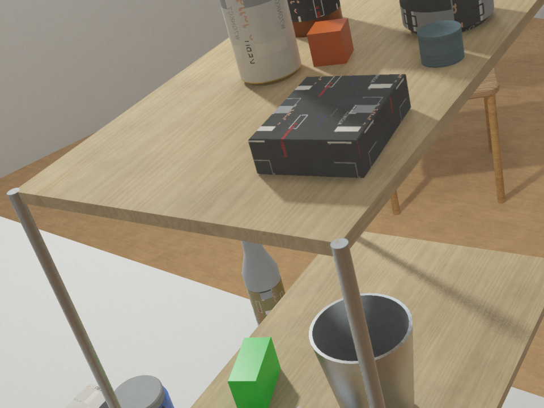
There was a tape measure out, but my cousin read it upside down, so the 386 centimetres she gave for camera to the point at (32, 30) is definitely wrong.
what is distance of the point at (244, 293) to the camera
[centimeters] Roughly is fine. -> 273
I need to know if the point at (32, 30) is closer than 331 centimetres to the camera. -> no
